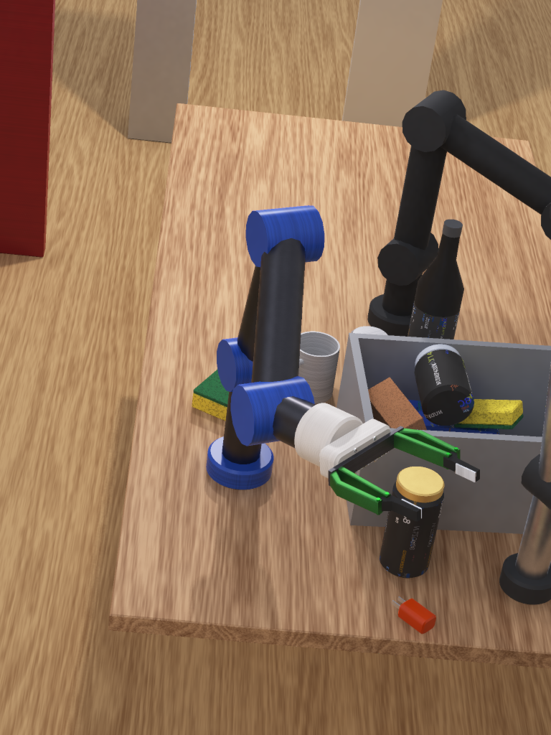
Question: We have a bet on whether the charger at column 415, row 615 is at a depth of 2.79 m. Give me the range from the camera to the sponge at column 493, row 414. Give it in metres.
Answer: 2.39

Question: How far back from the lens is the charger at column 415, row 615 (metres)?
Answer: 2.16

